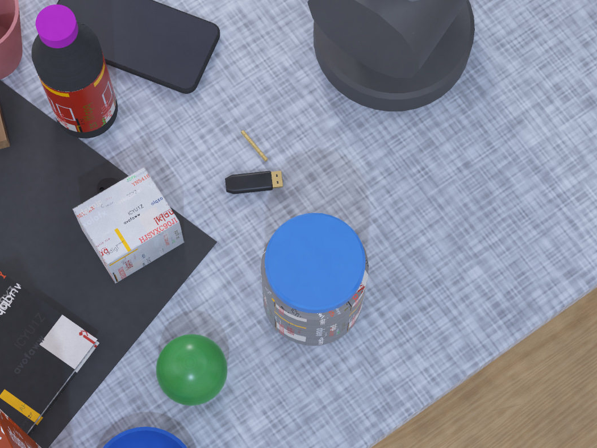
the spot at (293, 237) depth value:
1096 mm.
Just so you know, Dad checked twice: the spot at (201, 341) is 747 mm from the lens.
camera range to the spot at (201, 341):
747 mm.
